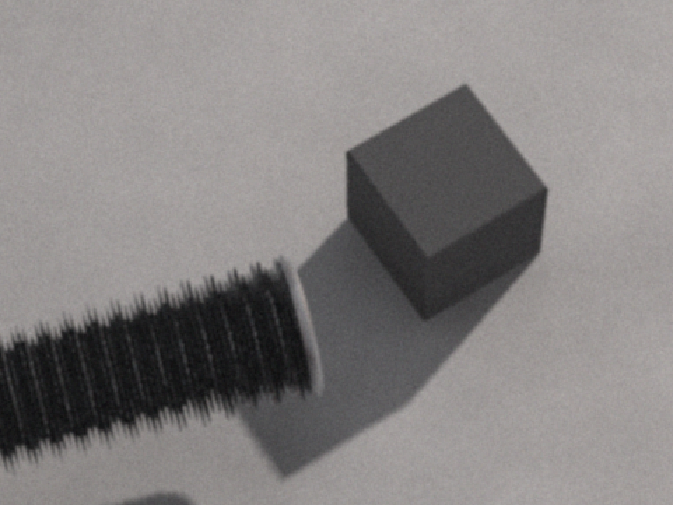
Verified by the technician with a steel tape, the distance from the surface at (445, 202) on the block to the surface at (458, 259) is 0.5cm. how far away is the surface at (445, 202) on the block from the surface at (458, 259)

0.5cm

